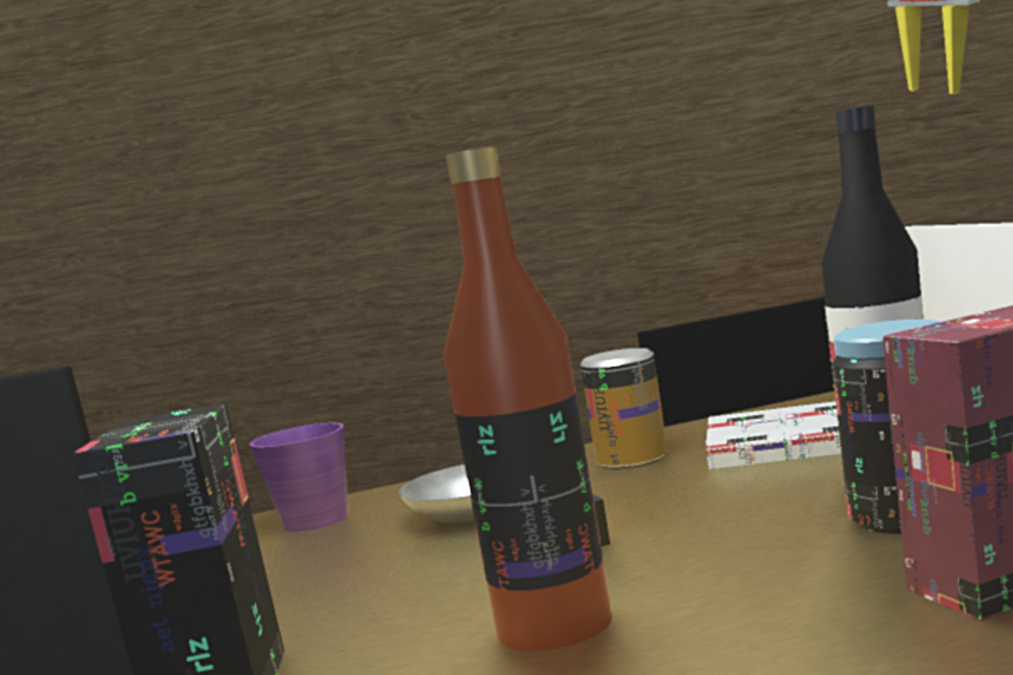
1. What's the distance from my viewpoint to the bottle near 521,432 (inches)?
about 23.8 inches
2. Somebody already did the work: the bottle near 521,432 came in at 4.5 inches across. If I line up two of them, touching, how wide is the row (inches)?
9 inches
